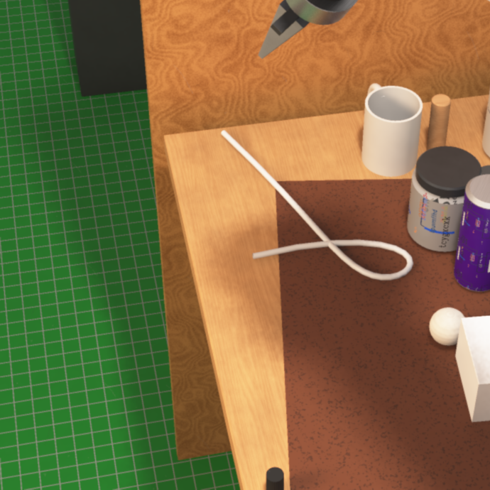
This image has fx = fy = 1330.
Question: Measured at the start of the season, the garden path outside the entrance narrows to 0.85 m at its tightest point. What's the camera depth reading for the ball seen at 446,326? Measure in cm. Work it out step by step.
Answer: Actual size ~ 3.0 cm
Edges: (431, 321), (458, 329)
Apparent size = sqrt((458 - 431)**2 + (329 - 321)**2) = 28 px
Depth = focal length * actual size / apparent size = 1330 * 3.0 / 28 = 142.5 cm
